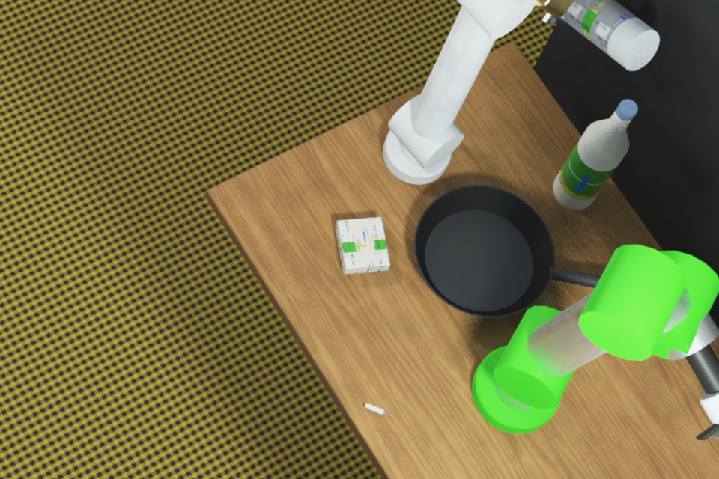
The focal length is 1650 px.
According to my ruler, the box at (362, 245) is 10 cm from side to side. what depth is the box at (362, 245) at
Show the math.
True span = 10.0 cm, as given
Opposite edges: (338, 249), (385, 241)
Span in pixels = √((385 − 338)² + (249 − 241)²) = 48 px
Distance = focal length × true span / span in pixels = 1650 × 10.0 / 48 = 343.8 cm
